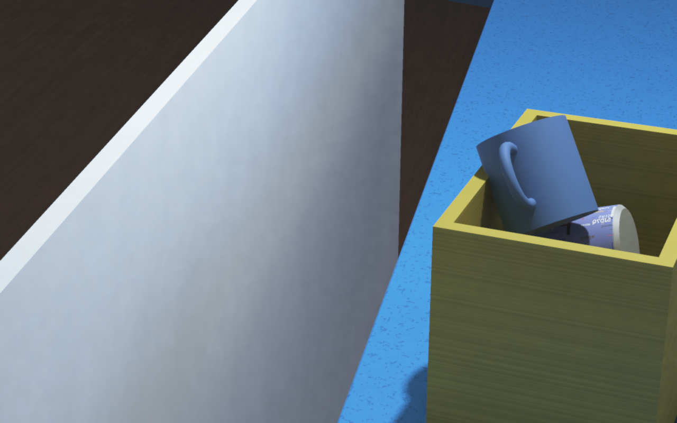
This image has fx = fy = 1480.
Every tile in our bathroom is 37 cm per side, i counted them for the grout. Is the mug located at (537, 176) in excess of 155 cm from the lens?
No

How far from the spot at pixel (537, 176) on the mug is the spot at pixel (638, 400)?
A straight line from the spot at pixel (537, 176) on the mug to the spot at pixel (638, 400) would be 21 cm long.

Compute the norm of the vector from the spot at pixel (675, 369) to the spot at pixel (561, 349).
Straight-line distance, the spot at pixel (675, 369) to the spot at pixel (561, 349): 14 cm.

